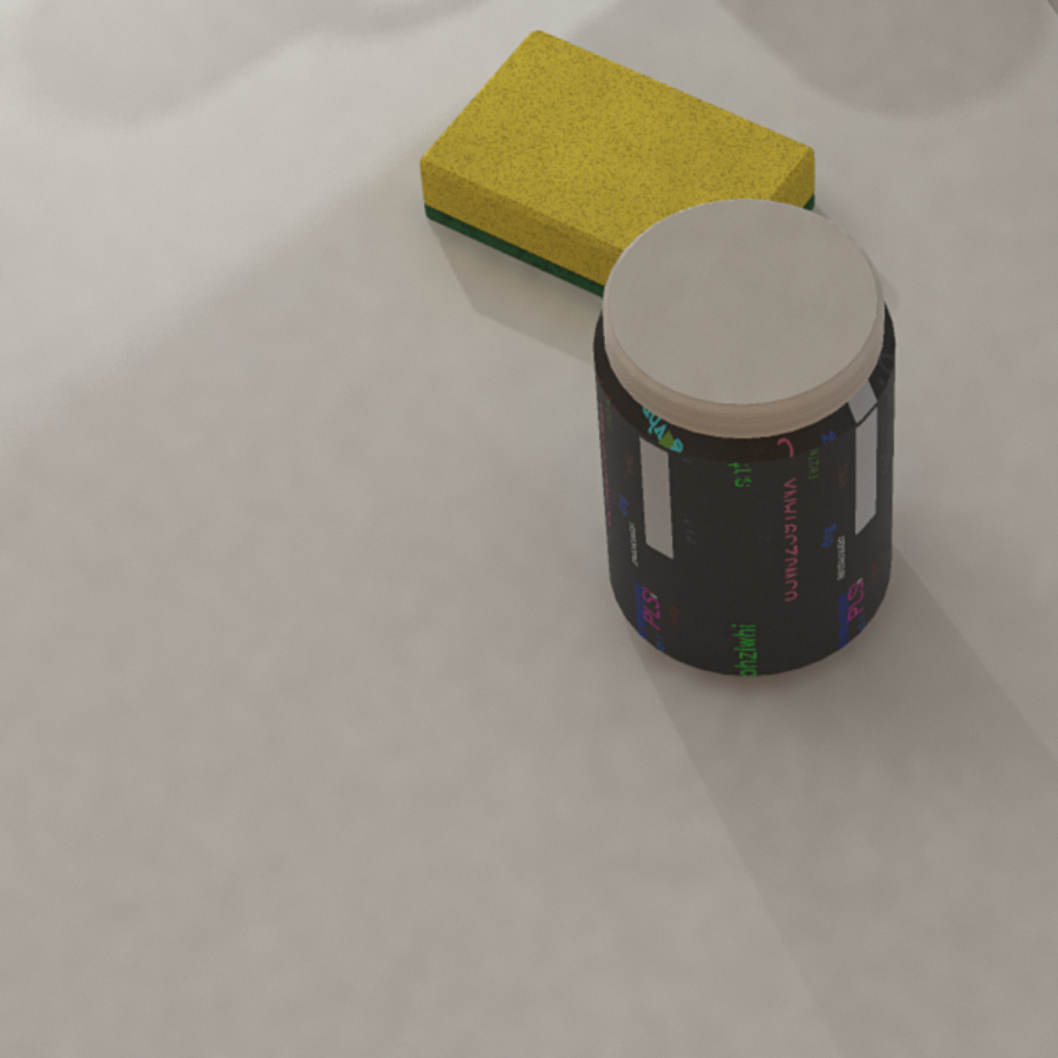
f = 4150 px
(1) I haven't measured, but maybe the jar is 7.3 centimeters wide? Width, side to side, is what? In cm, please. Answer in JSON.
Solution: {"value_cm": 8.7}
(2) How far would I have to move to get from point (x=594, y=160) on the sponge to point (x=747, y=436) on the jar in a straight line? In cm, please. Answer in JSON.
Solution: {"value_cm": 21.8}
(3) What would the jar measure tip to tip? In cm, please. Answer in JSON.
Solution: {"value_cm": 15}
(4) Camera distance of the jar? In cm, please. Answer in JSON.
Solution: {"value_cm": 118.9}
